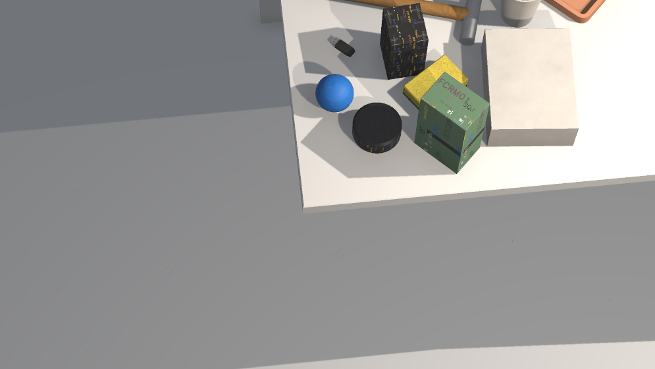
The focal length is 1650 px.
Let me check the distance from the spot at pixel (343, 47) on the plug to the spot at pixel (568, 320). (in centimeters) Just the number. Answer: 110
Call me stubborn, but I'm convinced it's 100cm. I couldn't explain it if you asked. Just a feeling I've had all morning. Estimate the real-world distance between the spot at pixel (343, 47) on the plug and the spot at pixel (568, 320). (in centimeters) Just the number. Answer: 110
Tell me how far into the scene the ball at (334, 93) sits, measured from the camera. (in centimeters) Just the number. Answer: 283
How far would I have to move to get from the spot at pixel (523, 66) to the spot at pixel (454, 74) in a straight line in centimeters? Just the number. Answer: 12
